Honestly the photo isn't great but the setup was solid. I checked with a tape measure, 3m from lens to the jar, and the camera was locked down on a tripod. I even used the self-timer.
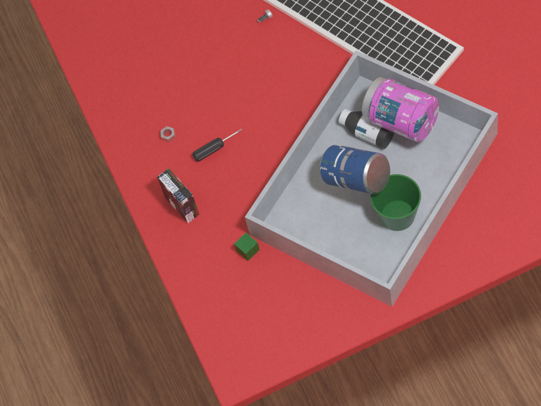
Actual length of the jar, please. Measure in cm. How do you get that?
Depth = 300.0 cm, as given
Opposite edges: (366, 94), (434, 123)
Size in the image = √((434 - 366)² + (123 - 94)²) = 74 px
Focal length ≈ 1540 px
True size = depth · size in the image / focal length = 300.0 · 74 / 1540 = 14.4 cm
